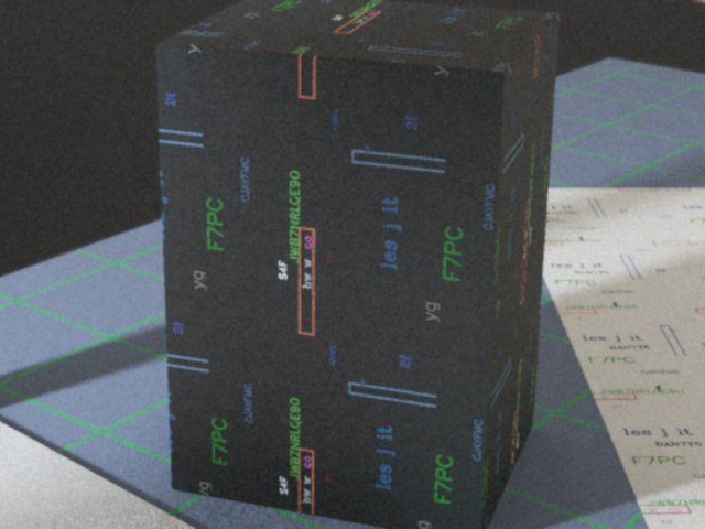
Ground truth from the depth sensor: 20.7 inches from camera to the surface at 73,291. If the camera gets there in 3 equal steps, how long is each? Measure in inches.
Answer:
6.9 inches
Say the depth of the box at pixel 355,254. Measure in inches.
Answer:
around 14 inches
